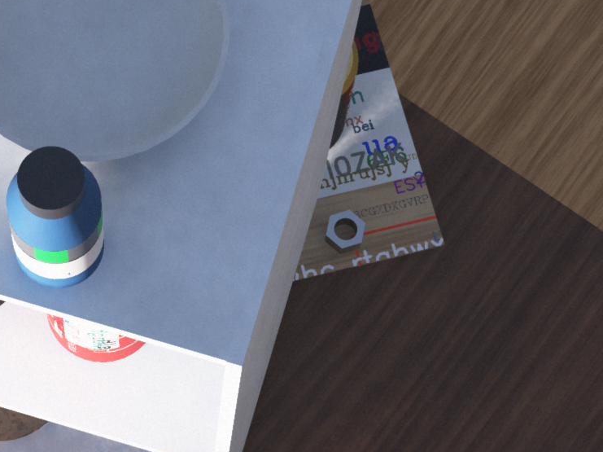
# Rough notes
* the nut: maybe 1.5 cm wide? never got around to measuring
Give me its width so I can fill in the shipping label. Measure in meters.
0.025 m
